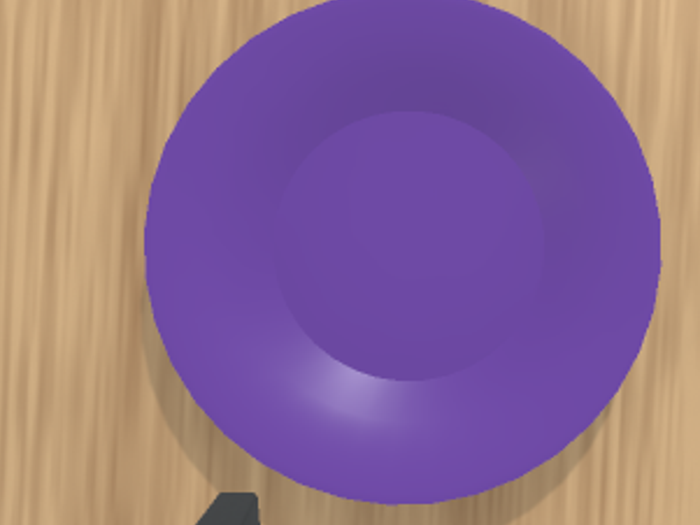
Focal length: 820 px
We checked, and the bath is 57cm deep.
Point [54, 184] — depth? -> About 26.9cm.
